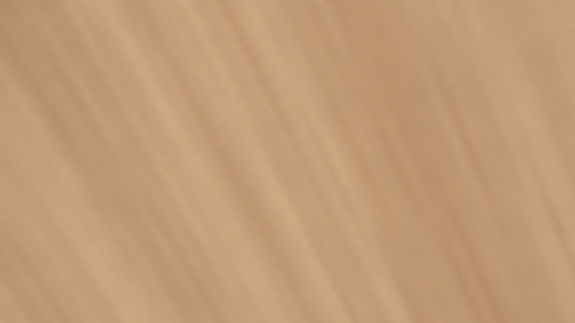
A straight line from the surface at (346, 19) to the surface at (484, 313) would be 6 cm long.
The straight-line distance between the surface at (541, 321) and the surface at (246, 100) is 6.6 cm.
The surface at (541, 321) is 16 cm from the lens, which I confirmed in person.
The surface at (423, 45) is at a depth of 13.7 cm.
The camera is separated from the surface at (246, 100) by 14.3 cm.
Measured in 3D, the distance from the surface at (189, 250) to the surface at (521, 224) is 5.8 cm.
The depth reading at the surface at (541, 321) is 16 cm.
